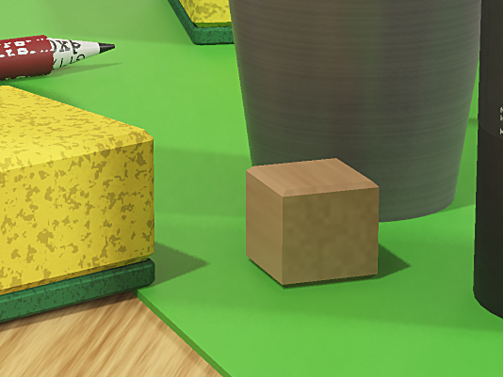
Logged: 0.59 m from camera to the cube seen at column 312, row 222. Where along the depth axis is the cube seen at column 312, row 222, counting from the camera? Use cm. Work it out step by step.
Depth = 59.0 cm (given)
So the depth is 59.0 cm.
